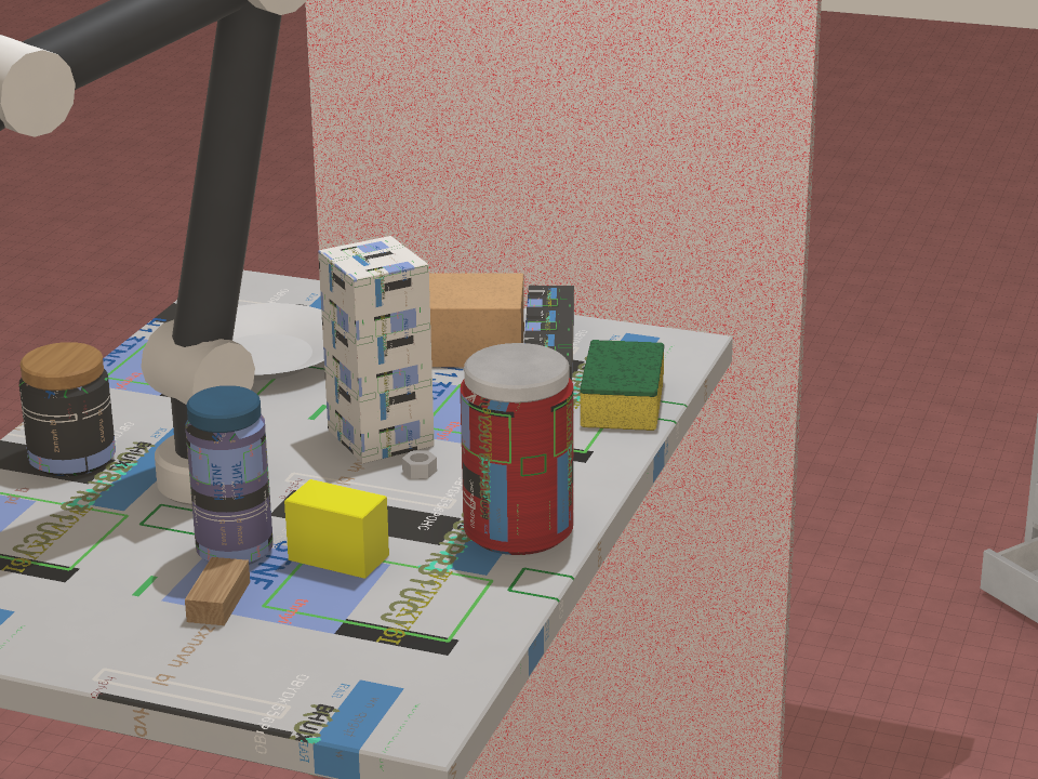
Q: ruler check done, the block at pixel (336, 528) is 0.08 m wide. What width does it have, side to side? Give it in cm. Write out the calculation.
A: Physical span ≈ 8.0 cm (from the question)
So the width is 8.0 cm.
